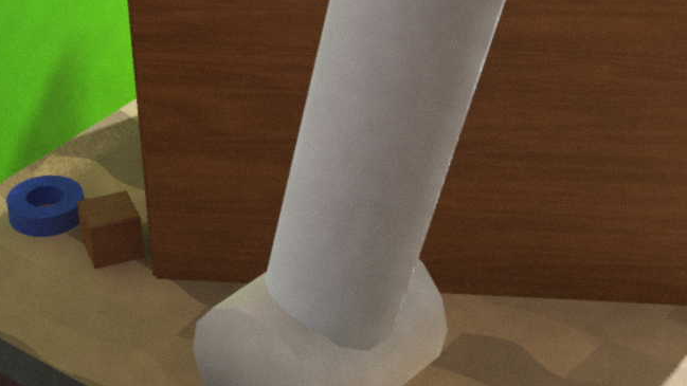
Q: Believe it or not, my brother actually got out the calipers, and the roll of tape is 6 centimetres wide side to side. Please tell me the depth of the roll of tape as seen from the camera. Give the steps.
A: True size ≈ 6.0 cm (given)
Edge pixels: (7, 206), (76, 206)
Size in pixels = 76 − 7 = 69 px
Focal length ≈ 1410 px
Depth = focal length × true size ÷ size in pixels = 1410 × 6.0 ÷ 69 = 122.6 cm
